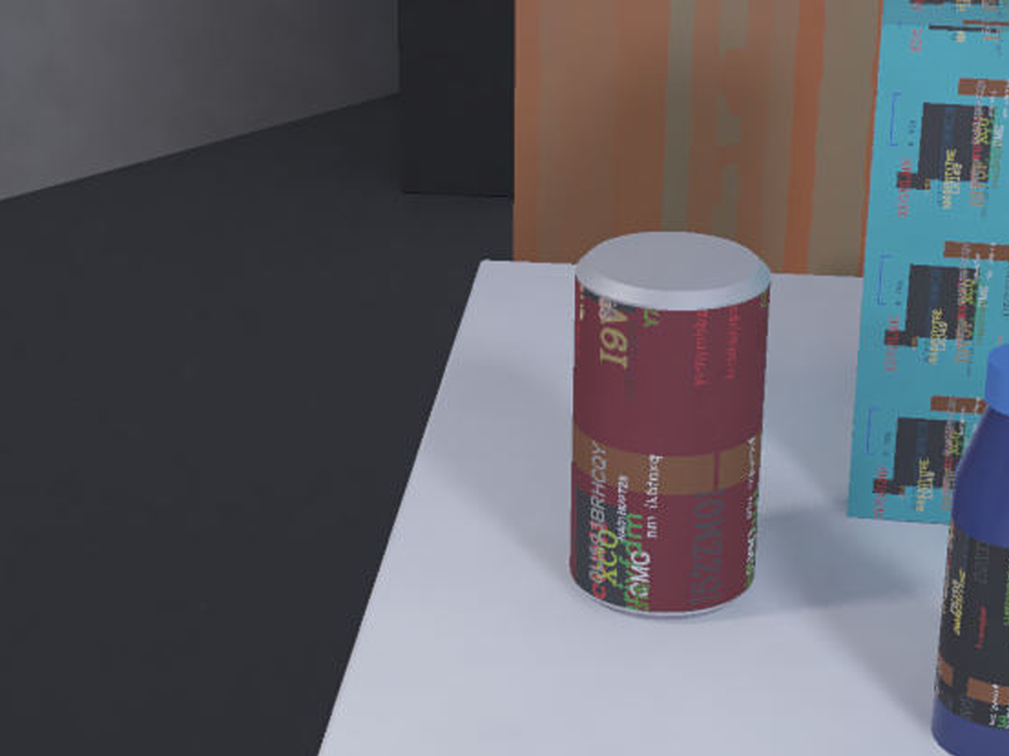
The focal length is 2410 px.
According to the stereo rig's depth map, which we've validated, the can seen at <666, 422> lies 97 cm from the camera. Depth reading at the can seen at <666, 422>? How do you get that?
Depth ≈ 97.0 cm (given)
Answer: 97.0 cm
